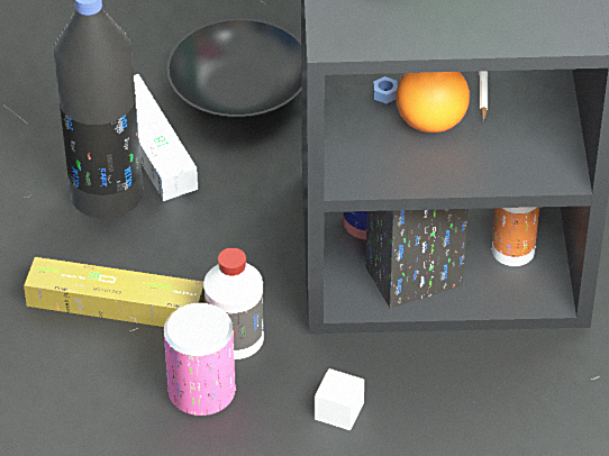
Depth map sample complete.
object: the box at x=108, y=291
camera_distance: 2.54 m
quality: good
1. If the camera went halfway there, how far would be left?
1.27 m.
